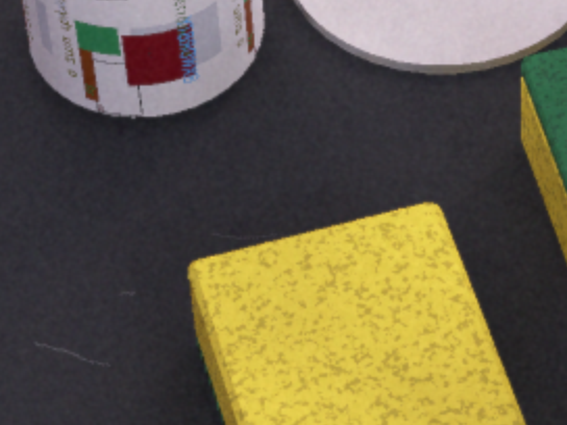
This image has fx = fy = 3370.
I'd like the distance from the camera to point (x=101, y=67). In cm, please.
101.2
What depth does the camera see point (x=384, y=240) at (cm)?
95.2
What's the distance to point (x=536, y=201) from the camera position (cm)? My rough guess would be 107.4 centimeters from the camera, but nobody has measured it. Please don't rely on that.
100.6
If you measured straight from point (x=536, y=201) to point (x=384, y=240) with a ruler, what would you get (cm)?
7.3
